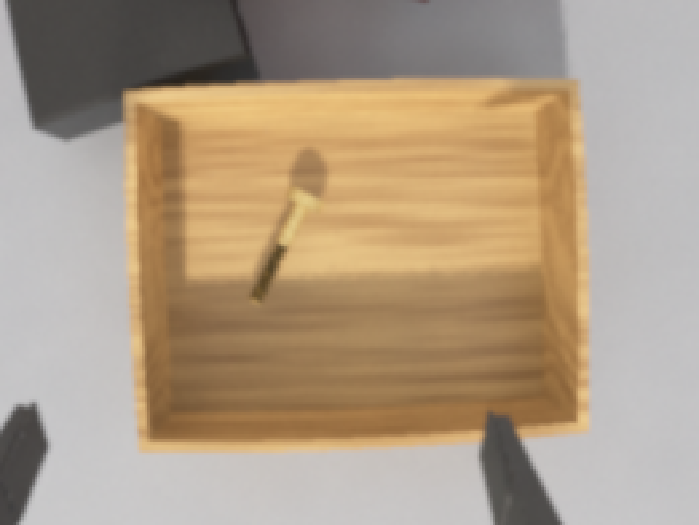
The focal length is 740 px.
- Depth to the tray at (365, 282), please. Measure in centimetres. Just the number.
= 18.9
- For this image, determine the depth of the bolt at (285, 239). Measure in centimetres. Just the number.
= 18.1
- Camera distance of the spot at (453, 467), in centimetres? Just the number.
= 19.5
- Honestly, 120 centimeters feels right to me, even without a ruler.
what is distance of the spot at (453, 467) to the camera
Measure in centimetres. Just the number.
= 19.5
